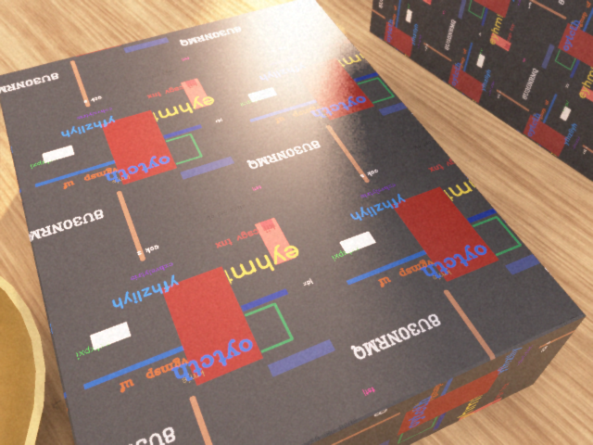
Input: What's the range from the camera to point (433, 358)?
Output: 18.7 cm.
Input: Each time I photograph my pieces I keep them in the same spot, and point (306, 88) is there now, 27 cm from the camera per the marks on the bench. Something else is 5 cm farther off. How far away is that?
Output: 32 cm.
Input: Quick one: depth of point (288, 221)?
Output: 22.2 cm.
